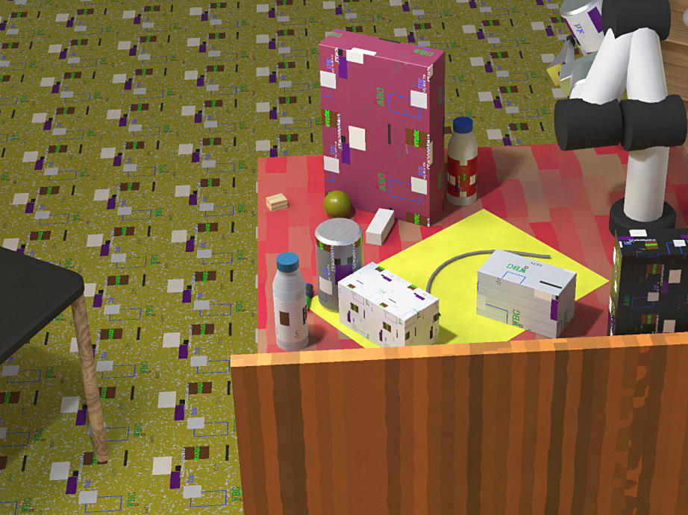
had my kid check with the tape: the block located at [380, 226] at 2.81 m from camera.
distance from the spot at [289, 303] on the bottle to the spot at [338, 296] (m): 0.14
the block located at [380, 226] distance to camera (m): 2.81
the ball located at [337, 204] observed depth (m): 2.85
